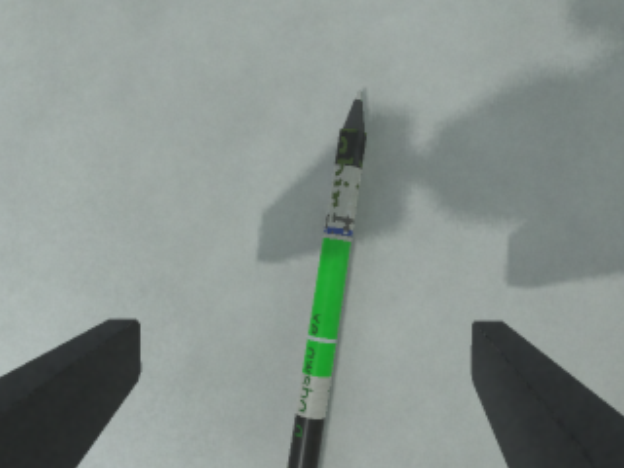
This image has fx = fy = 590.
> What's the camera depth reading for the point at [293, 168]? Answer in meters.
Around 0.206 metres
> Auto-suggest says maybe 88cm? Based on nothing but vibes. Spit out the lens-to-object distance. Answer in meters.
Around 0.206 metres
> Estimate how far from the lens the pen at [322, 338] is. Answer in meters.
Around 0.189 metres
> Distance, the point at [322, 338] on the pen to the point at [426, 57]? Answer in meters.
Around 0.1 metres
